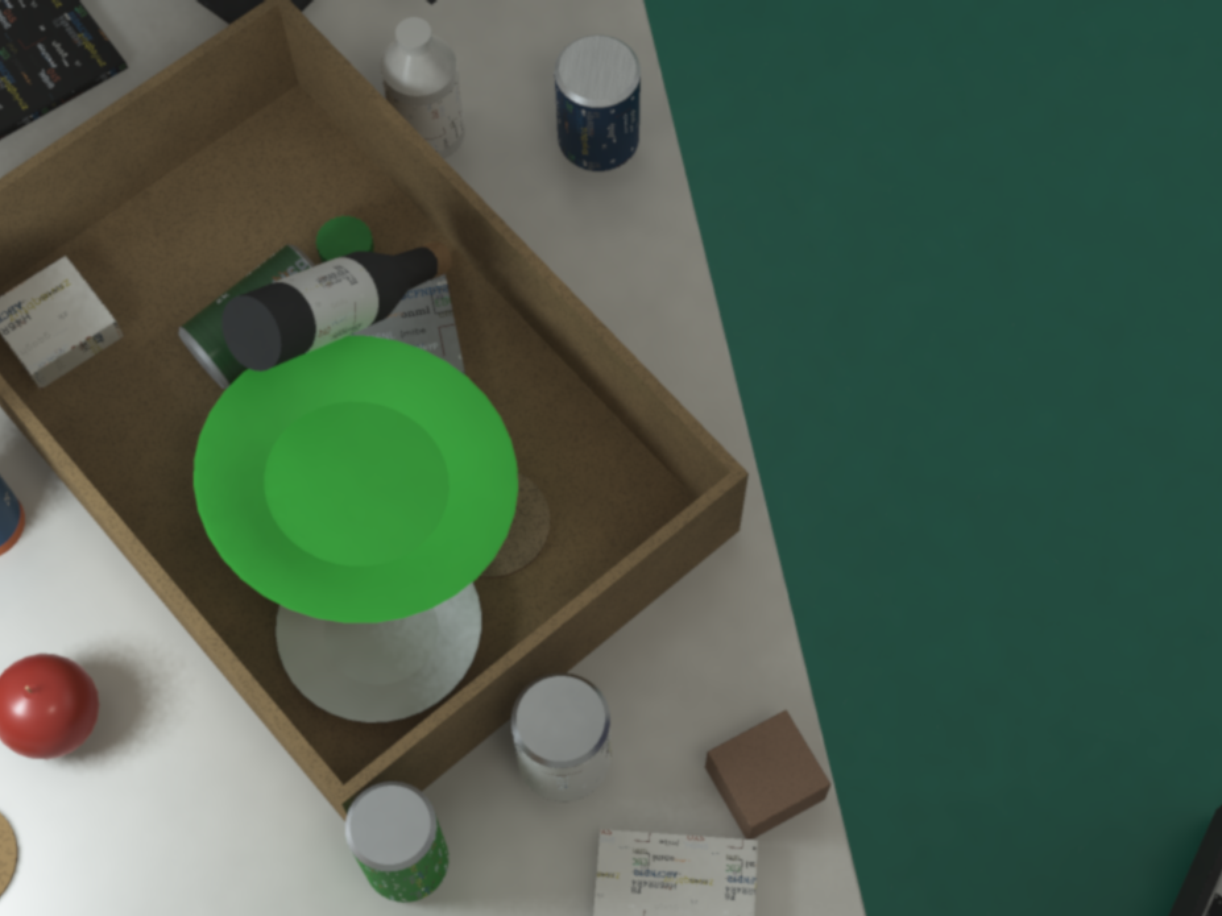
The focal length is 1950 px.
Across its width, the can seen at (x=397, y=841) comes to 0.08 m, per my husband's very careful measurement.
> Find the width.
I'll go with the given 0.08 m.
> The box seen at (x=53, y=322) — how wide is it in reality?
0.11 m wide.
